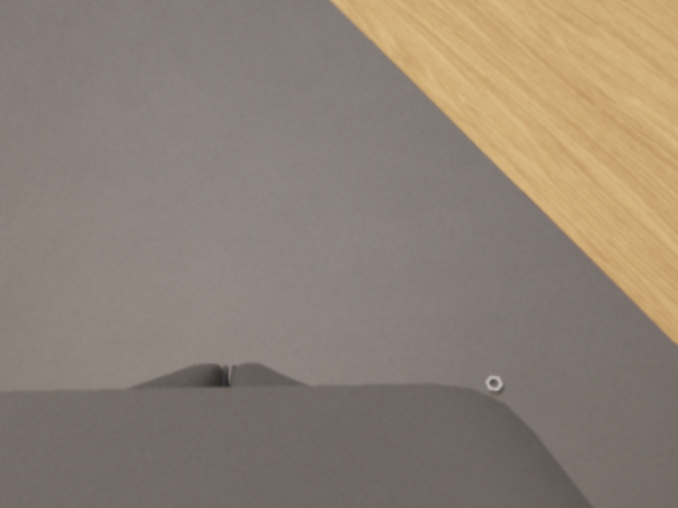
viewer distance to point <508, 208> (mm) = 517
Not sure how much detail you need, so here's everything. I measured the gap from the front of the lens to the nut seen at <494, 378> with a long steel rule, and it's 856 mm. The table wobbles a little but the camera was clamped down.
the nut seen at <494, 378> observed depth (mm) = 856
